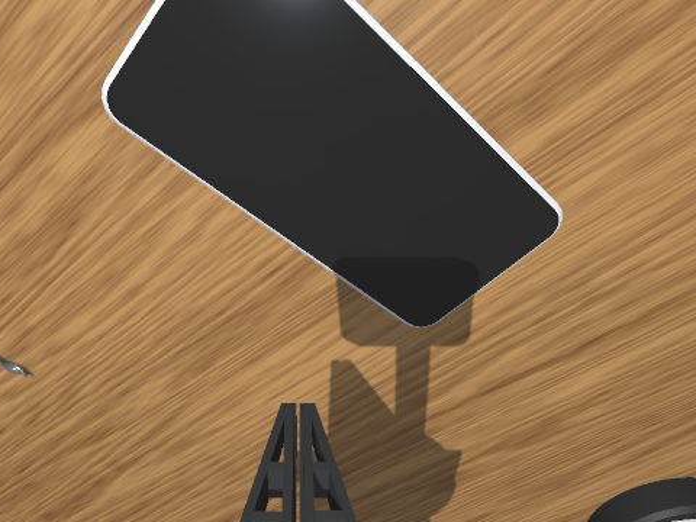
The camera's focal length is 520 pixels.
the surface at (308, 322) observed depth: 23.2 cm
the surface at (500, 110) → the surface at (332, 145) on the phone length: 5.9 cm
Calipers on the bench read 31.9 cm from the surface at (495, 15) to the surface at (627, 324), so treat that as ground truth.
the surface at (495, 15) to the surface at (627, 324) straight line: 31.9 cm
